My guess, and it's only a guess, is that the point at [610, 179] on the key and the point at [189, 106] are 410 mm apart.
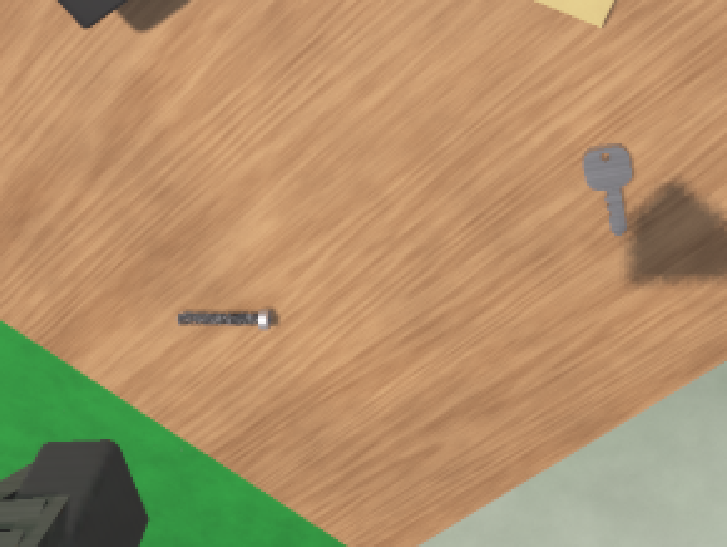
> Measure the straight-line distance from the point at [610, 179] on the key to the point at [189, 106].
About 166 mm, straight-line.
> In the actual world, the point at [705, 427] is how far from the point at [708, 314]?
About 381 mm.
